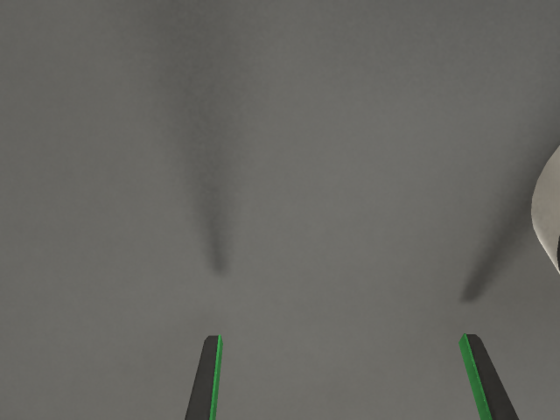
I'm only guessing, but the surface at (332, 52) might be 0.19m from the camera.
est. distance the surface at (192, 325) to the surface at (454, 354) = 0.084m
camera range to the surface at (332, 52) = 0.089m
